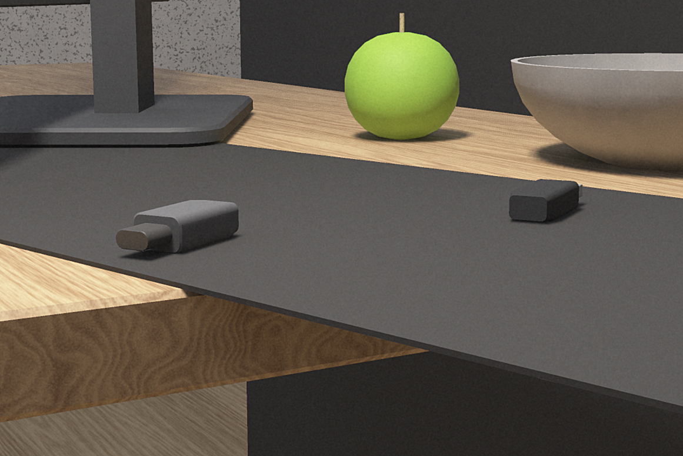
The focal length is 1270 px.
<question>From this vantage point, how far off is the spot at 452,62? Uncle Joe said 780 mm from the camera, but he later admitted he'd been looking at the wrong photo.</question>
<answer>around 669 mm</answer>
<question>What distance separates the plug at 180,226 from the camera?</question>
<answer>around 371 mm</answer>
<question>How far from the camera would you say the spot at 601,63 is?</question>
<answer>around 649 mm</answer>
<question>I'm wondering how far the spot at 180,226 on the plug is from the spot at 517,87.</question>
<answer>around 251 mm</answer>
